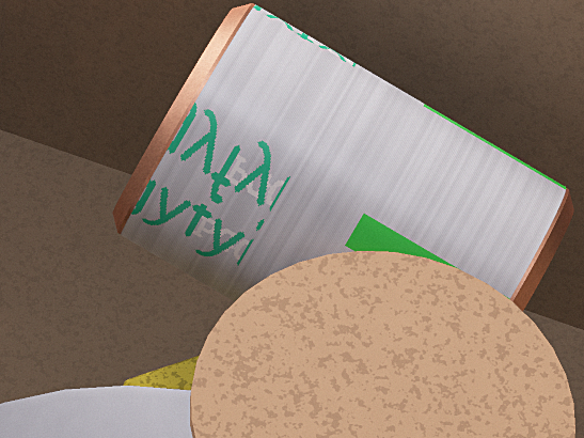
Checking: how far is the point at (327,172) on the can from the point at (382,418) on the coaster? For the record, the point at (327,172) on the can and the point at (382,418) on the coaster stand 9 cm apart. Straight line: 9 cm.
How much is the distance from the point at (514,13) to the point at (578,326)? It comes to 14.6 cm.
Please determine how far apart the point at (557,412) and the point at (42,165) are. It comes to 29.7 cm.
